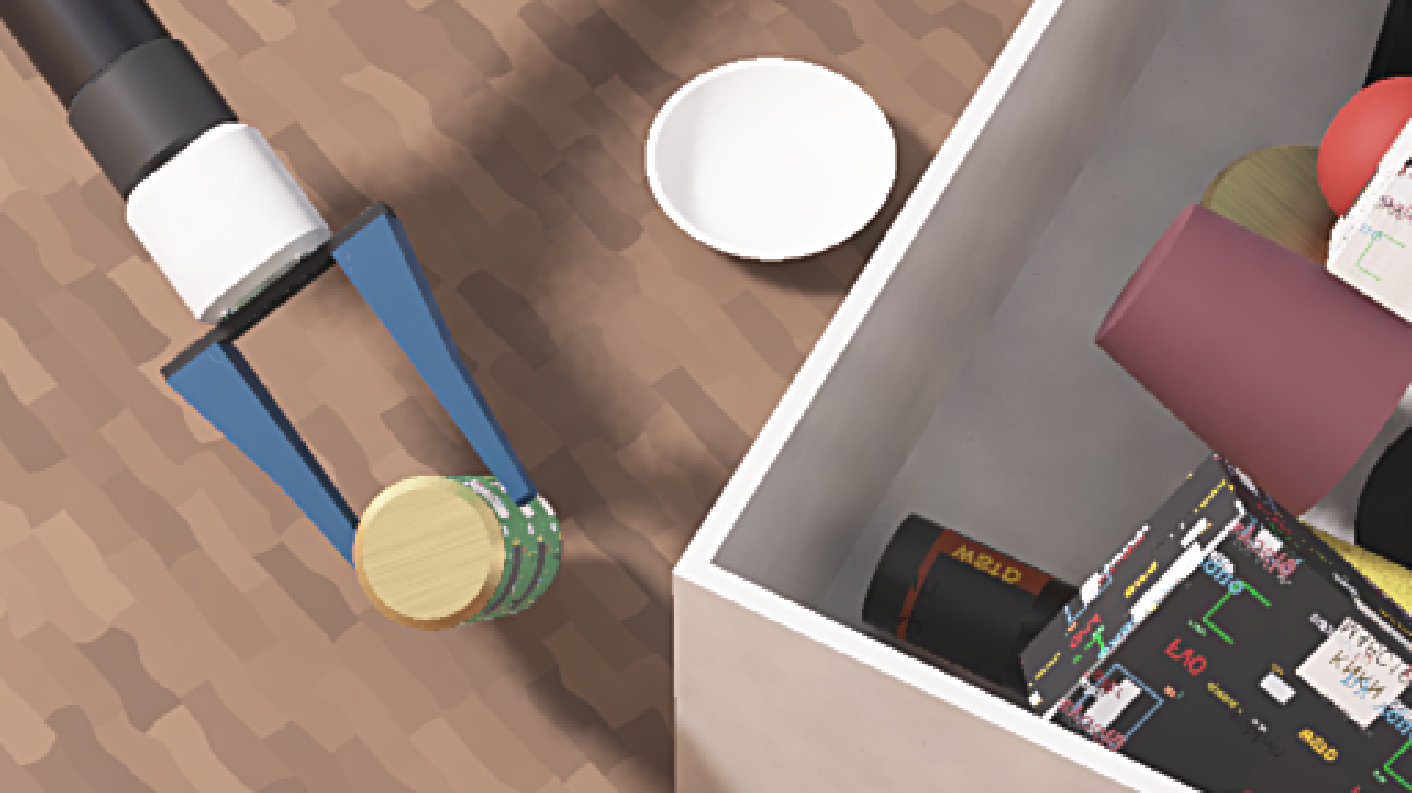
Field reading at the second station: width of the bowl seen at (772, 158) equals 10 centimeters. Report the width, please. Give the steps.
Real size ~ 10.0 cm (from the question)
Answer: 10.0 cm
